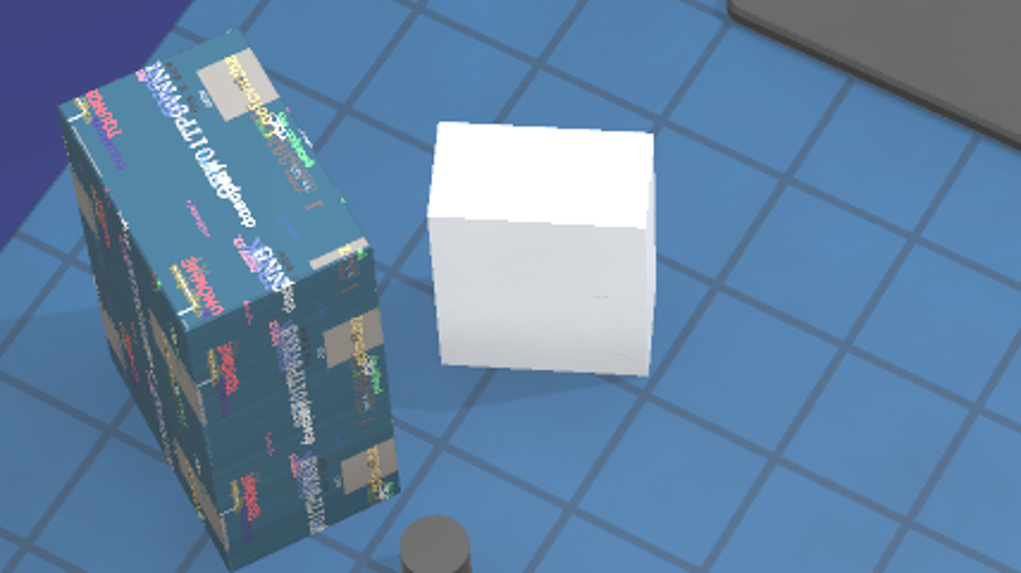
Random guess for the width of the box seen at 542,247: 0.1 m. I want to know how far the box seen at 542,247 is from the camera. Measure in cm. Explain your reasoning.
Actual size ≈ 7.5 cm
Edges: (431, 242), (655, 255)
Size in the image = √((655 - 431)² + (255 - 242)²) = 224 px
Focal length ≈ 4380 px
Depth = focal length × actual size / size in the image = 4380 × 7.5 / 224 = 146.7 cm
